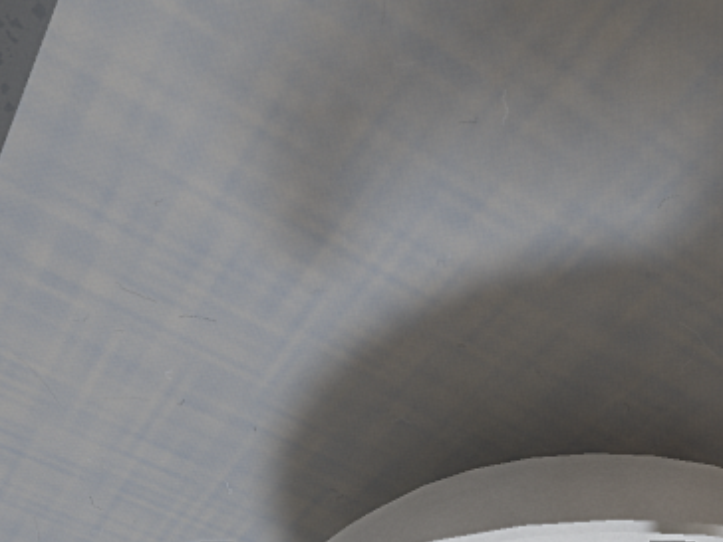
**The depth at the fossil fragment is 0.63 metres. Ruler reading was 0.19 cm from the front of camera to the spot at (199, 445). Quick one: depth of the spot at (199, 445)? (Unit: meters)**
I think there's been a mix-up: it looks like 0.19 metres, not 0.19 cm.

